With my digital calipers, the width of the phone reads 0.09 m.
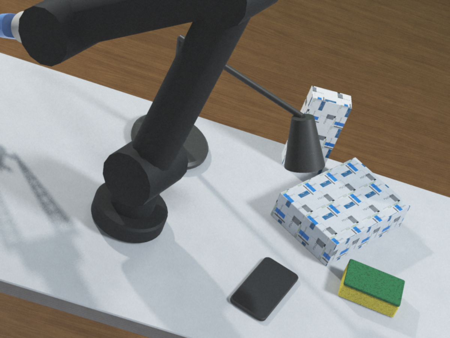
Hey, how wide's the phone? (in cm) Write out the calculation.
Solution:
Real span ≈ 9.0 cm (as stated)
So the width is 9.0 cm.
